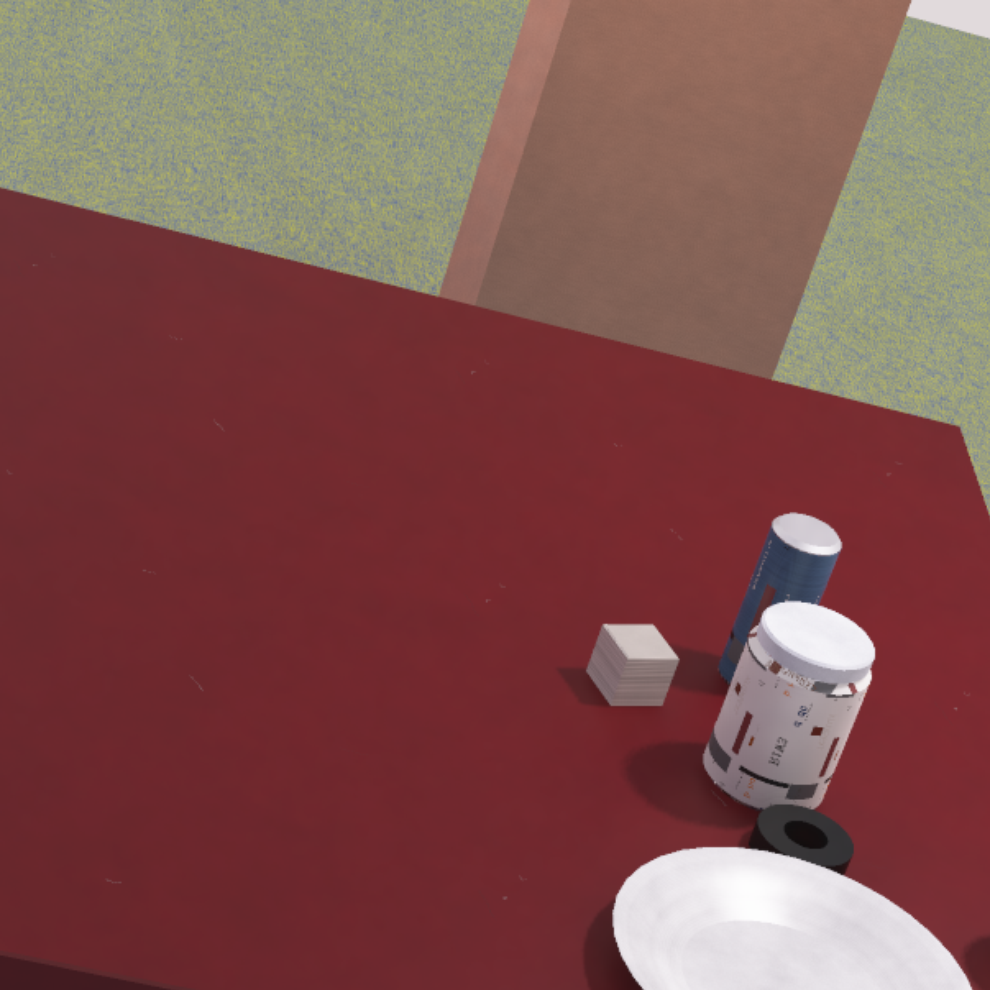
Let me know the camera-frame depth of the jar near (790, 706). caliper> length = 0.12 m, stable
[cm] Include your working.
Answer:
True size = 12.0 cm (given)
Edge pixels: (751, 808), (828, 609)
Size in the image = √((828 - 751)² + (808 - 609)²) = 213 px
Focal length ≈ 3230 px
Distance from the camera = focal length · true size / size in the image = 3230 · 12.0 / 213 = 182.0 cm
